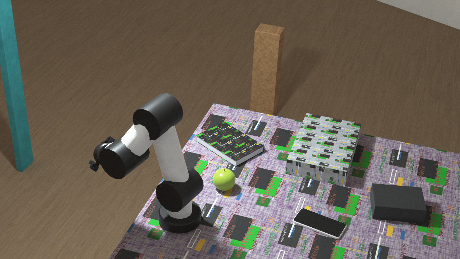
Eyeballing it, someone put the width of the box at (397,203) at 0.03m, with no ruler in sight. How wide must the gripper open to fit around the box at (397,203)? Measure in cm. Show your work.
Depth ≈ 203.3 cm
Edges: (370, 201), (425, 205)
Size in pixels = √((425 - 370)² + (205 - 201)²) = 55 px
Focal length ≈ 710 px
True size = depth · size in pixels / focal length = 203.3 · 55 / 710 = 15.7 cm
